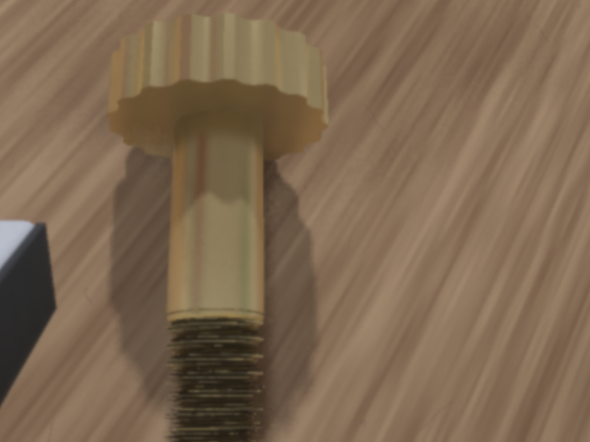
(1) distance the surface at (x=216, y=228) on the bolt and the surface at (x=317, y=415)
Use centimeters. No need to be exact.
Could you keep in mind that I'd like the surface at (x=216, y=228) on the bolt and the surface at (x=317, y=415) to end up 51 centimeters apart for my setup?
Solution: 6 centimeters.
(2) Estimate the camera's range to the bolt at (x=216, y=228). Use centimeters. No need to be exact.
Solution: 13 centimeters.
